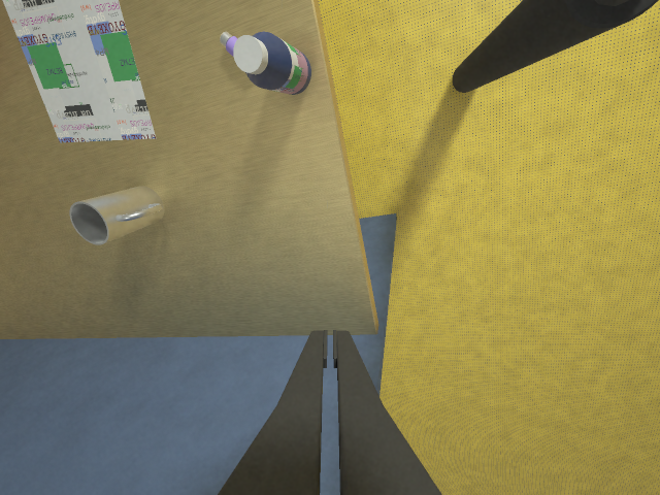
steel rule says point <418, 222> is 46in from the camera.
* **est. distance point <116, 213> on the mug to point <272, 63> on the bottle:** 13.1in
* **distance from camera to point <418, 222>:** 46in
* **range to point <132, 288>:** 24.7in
